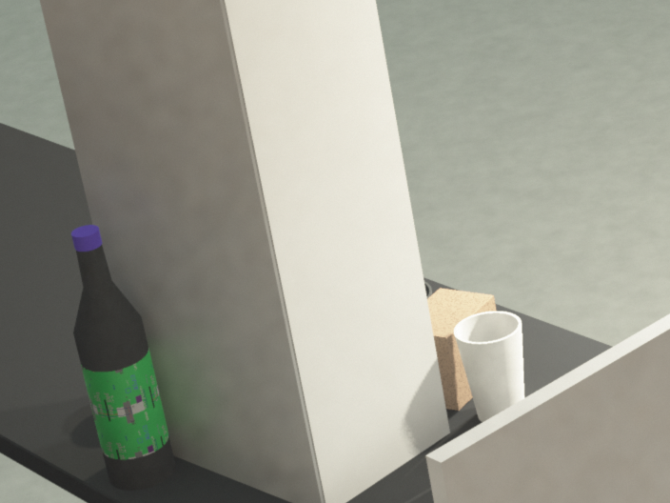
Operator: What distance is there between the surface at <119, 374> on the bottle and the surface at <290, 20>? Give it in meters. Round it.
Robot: 0.5 metres
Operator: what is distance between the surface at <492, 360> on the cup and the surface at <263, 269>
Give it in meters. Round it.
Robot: 0.3 metres
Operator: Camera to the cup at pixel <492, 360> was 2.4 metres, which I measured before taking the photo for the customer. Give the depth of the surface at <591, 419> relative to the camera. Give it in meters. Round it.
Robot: 2 metres
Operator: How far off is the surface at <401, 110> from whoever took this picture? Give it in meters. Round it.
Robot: 5.3 metres
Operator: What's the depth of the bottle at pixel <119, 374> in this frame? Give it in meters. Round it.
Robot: 2.4 metres
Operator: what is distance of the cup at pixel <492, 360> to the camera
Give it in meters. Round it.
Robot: 2.4 metres
